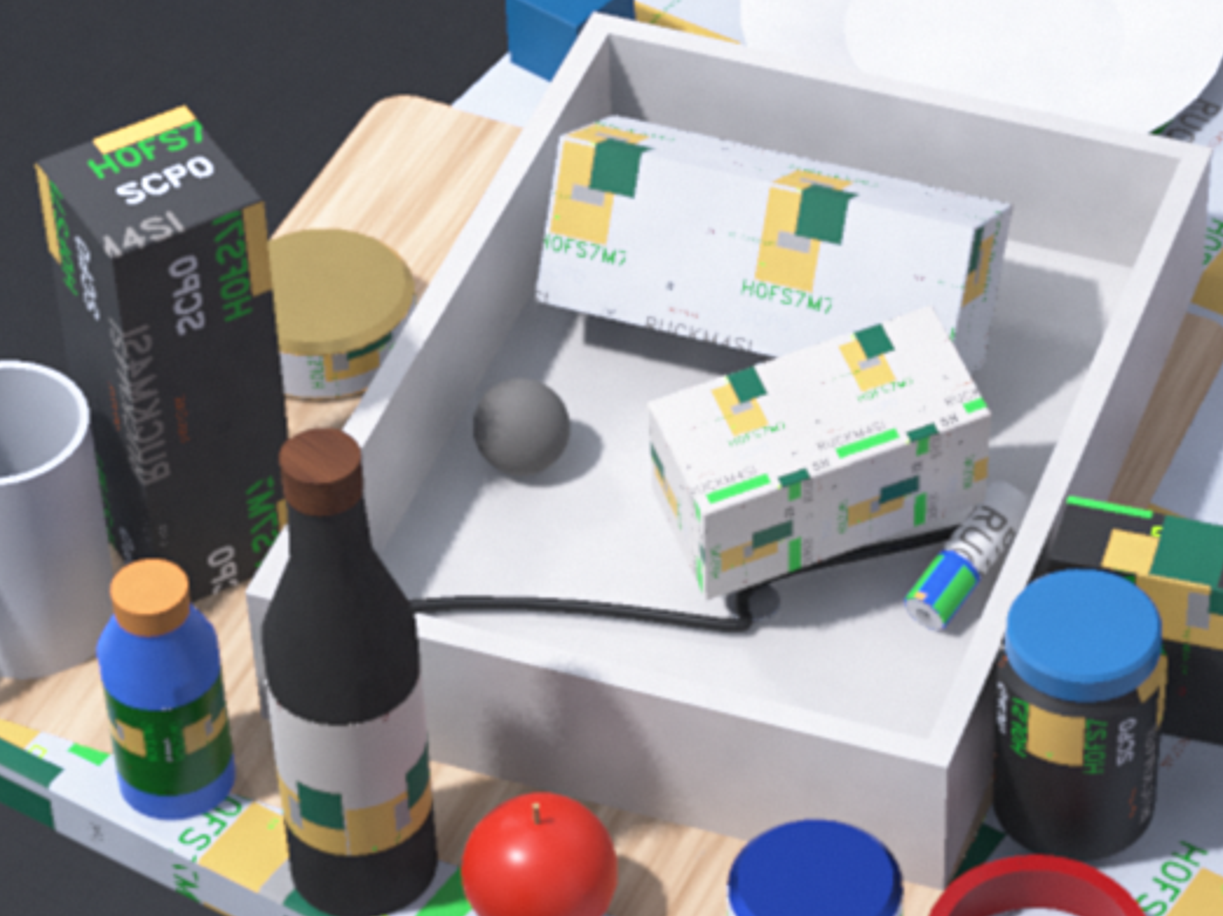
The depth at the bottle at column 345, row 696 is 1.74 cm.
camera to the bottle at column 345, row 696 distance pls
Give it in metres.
1.74 cm can't be right. It looks like about 1.74 metres.
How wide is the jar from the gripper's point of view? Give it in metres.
0.07 metres
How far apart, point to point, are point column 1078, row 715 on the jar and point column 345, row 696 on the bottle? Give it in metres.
0.29 metres
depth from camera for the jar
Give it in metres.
1.8 metres
